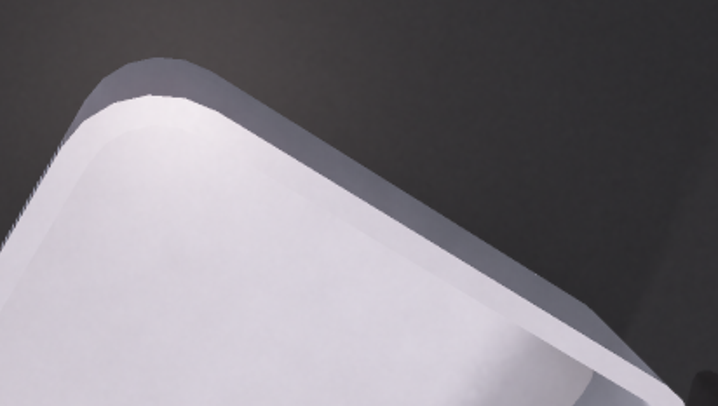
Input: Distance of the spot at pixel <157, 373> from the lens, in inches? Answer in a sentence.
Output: The range from the camera to the spot at pixel <157, 373> is 10.7 inches.
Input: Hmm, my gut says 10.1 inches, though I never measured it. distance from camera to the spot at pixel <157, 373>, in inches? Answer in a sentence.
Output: The camera sees the spot at pixel <157, 373> at a depth of 10.7 inches.
